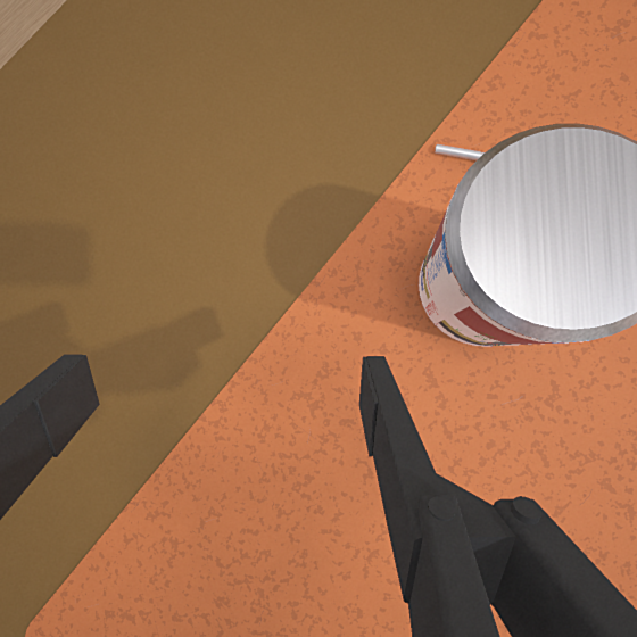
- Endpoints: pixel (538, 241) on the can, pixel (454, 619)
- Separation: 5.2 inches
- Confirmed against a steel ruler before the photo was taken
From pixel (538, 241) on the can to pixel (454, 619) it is 5.2 inches.
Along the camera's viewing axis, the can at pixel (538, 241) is 5.8 inches out.
